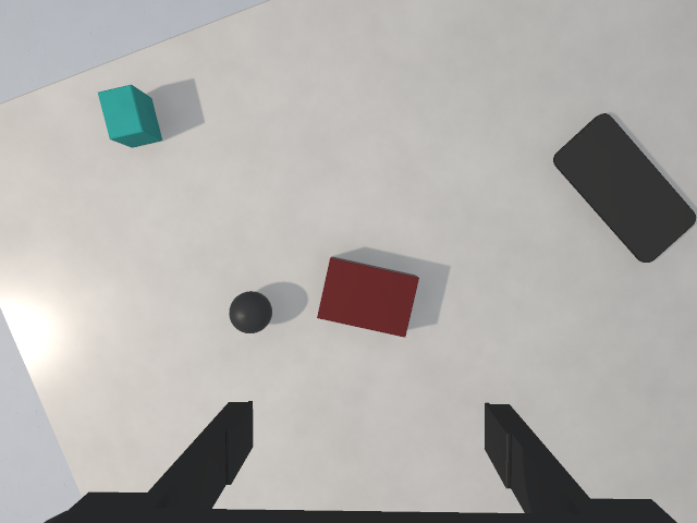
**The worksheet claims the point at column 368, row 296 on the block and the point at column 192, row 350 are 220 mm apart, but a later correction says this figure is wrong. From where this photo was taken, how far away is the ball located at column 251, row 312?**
435 mm.

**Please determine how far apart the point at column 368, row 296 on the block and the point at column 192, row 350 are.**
200 mm.

